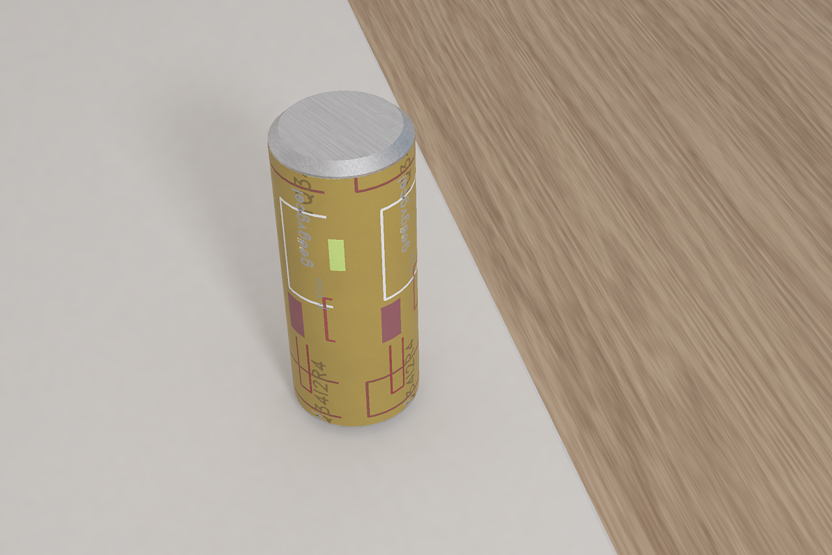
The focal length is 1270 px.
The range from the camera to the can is 46 cm.
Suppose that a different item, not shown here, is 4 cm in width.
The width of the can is 5 cm.
